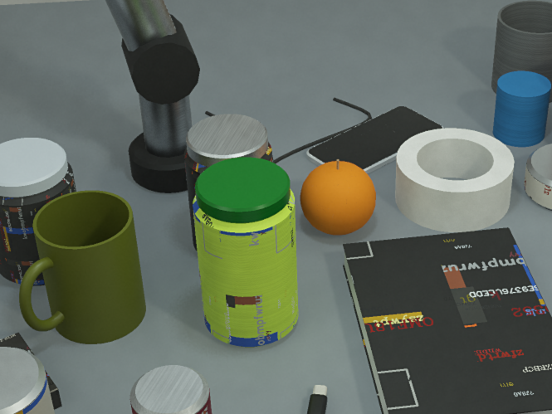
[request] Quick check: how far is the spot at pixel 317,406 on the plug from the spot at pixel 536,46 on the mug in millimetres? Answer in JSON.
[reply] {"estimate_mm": 544}
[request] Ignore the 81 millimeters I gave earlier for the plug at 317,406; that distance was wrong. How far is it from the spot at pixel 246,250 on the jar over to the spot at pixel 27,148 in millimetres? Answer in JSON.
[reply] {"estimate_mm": 255}
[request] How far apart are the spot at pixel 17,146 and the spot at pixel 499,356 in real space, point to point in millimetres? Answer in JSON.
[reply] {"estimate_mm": 471}
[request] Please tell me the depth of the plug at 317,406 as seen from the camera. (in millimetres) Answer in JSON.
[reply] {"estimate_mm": 883}
